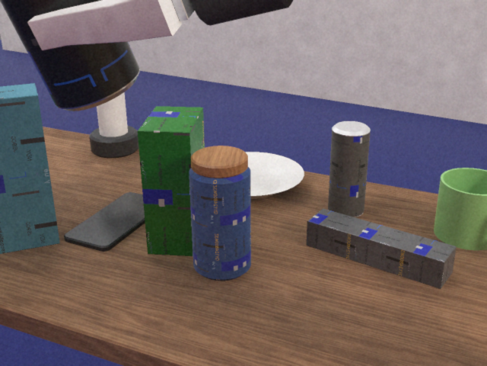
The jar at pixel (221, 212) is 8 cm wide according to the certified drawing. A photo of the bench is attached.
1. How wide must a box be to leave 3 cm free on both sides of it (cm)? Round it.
14
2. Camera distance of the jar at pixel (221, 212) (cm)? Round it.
83
